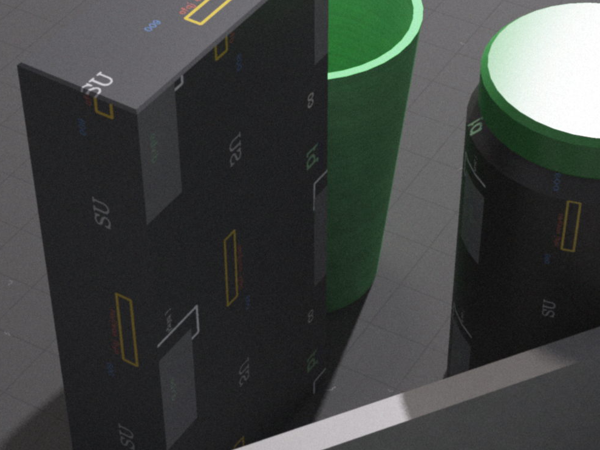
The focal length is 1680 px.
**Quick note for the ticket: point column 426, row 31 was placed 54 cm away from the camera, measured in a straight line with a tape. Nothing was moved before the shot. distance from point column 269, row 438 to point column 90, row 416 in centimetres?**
5 centimeters

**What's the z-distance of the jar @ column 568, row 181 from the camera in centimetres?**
34.8 centimeters

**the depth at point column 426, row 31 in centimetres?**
54 centimeters

